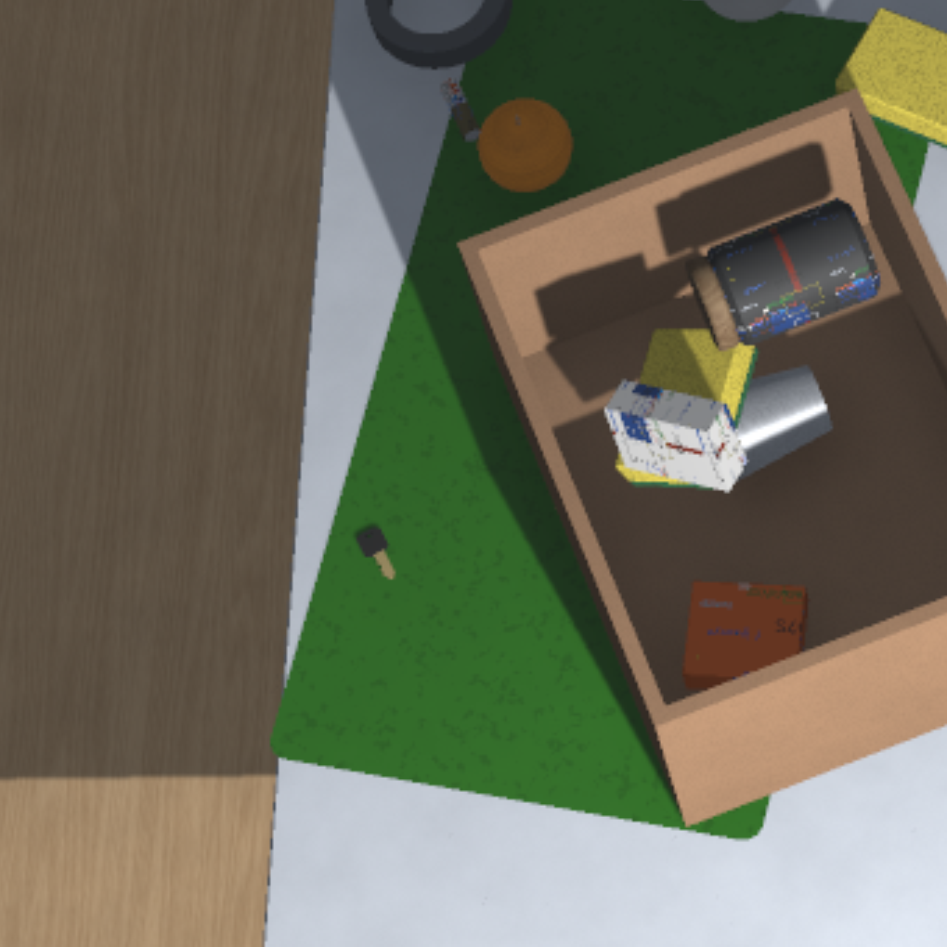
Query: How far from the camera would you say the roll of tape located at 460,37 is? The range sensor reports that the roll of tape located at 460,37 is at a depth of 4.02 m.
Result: 4.02 m
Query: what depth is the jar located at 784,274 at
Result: 3.7 m
